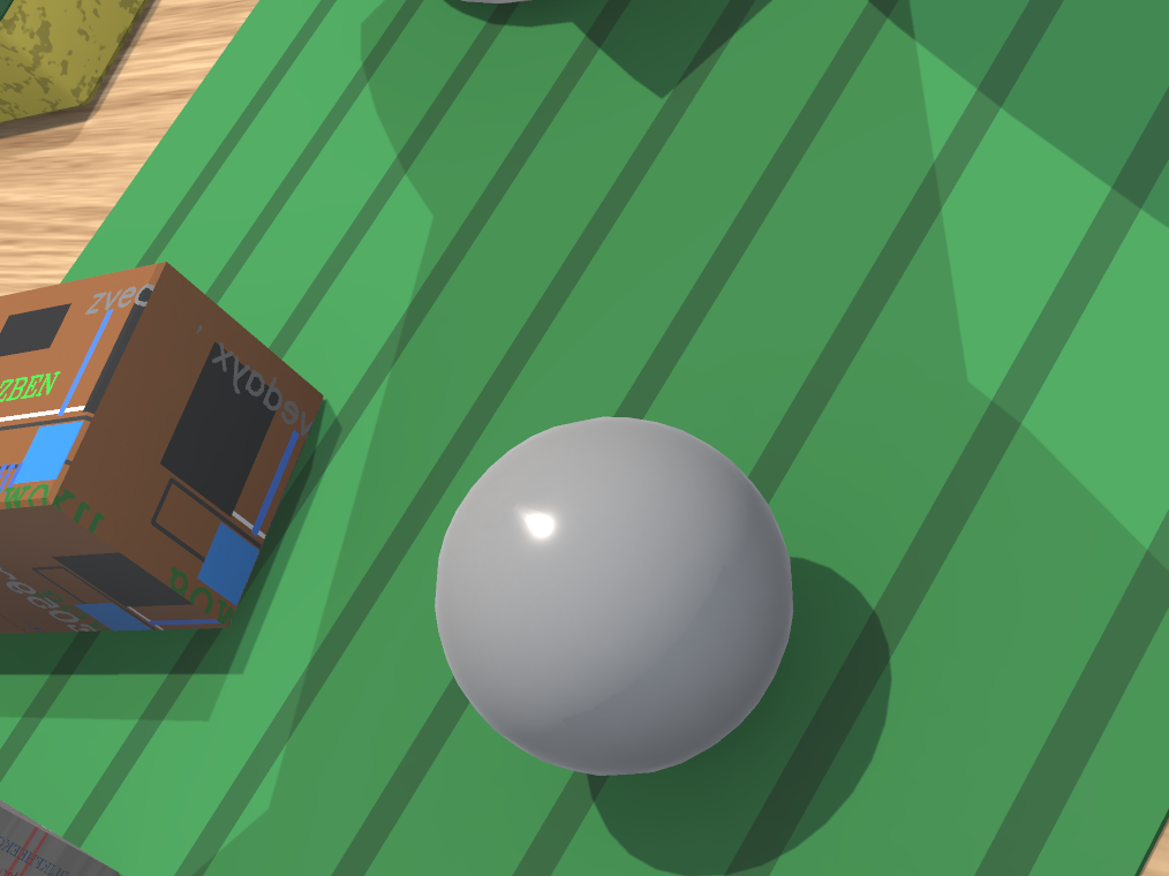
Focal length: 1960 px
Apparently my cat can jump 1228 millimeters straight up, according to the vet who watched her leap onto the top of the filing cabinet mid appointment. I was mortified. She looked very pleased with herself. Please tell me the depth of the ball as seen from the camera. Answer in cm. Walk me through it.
Actual size ~ 4.1 cm
Edges: (436, 596), (792, 596)
Size in pixels = 792 - 436 = 356 px
Distance from the camera = focal length * actual size / size in pixels = 1960 * 4.1 / 356 = 22.6 cm
